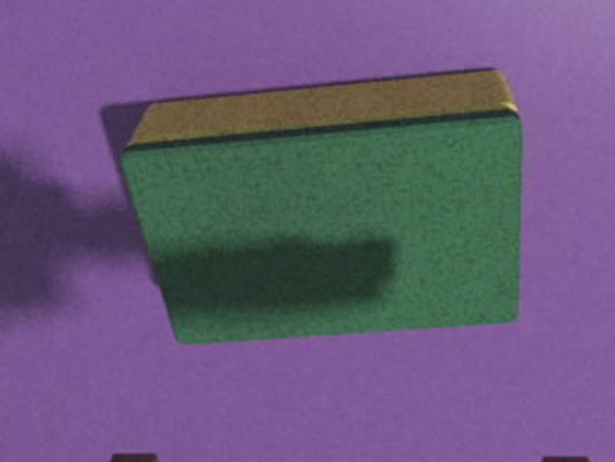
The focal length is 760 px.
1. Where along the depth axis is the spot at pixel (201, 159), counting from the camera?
about 17 centimeters
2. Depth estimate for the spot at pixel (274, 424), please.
about 25.9 centimeters
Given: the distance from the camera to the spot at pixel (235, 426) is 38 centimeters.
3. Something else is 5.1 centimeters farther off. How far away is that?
43.1 centimeters
